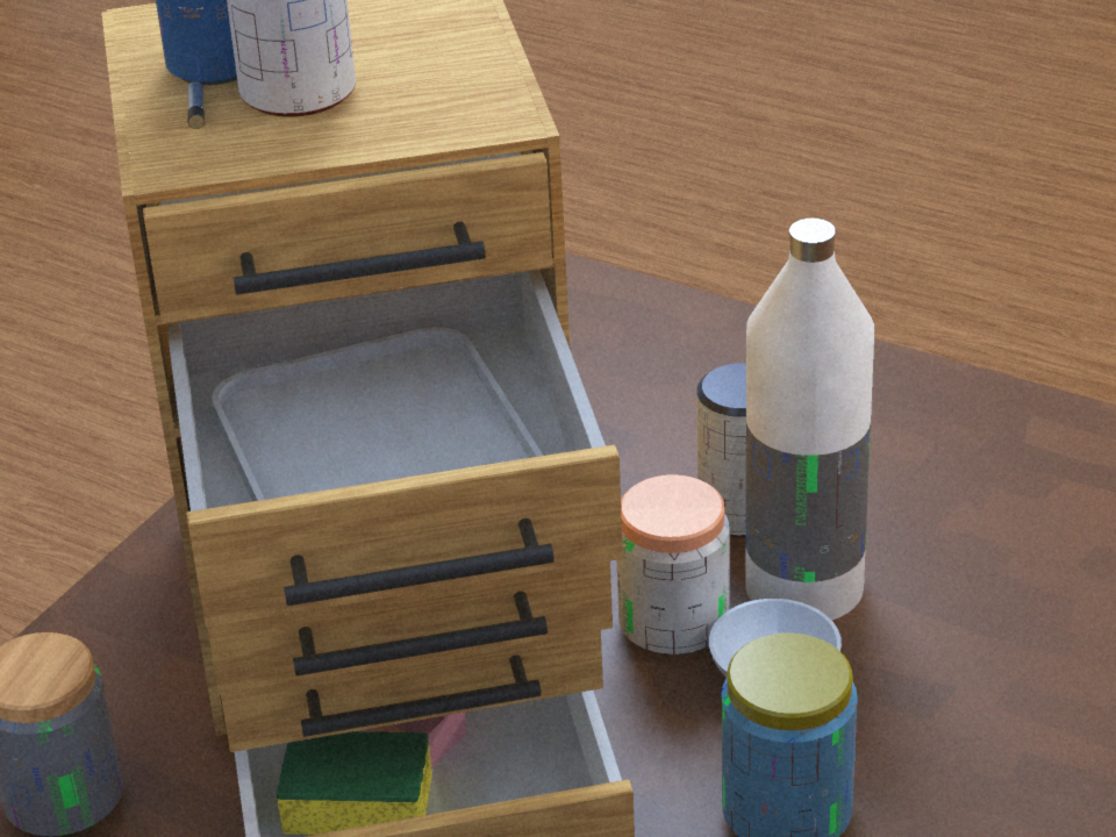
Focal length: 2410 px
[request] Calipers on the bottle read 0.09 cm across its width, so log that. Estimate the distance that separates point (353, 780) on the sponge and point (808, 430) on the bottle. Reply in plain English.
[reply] That's roughly 0.39 meters.
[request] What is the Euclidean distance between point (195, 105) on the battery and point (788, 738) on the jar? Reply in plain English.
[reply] Straight line: 0.54 meters.
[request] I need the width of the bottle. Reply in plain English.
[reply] Roughly 0.09 meters. The 0.09 cm figure must have the wrong number or unit.
